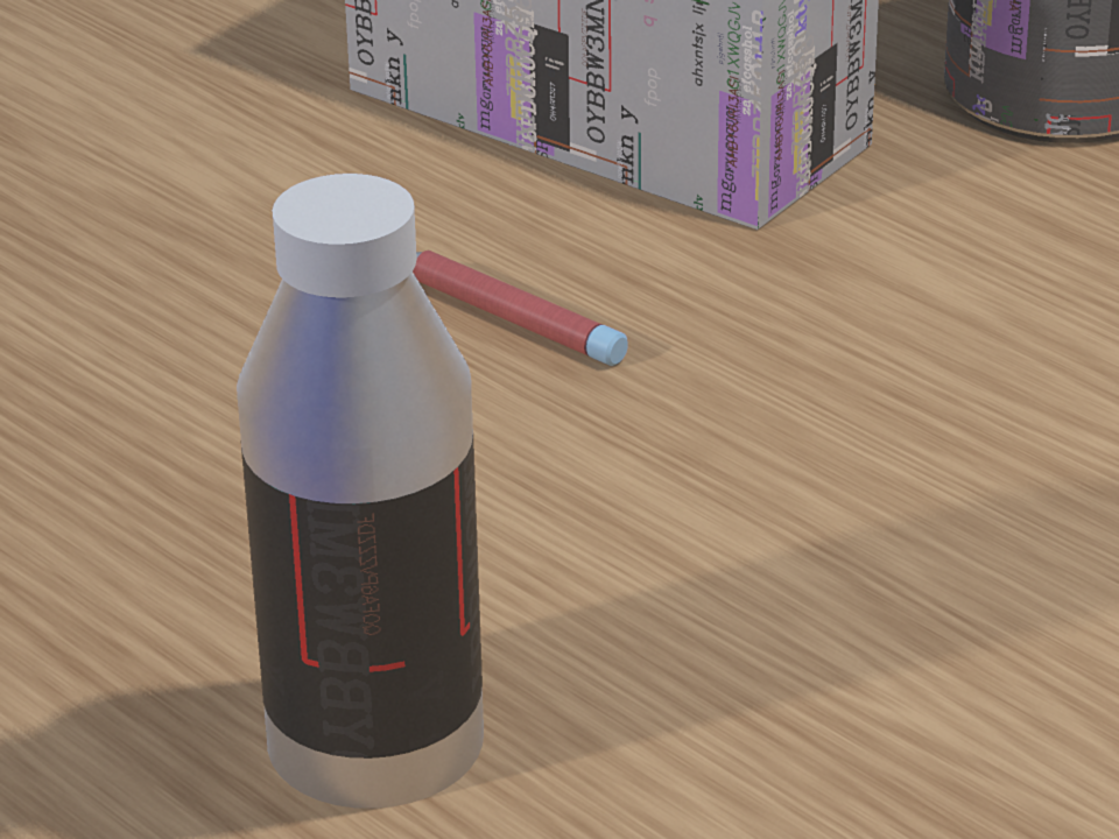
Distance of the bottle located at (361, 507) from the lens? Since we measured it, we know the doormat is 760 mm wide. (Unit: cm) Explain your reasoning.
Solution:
True span ≈ 5.1 cm
Opposite edges: (246, 499), (475, 481)
Span in the image = √((475 − 246)² + (499 − 481)²) = 230 px
Focal length ≈ 3100 px
Distance = focal length × true span / span in the image = 3100 × 5.1 / 230 = 68.7 cm
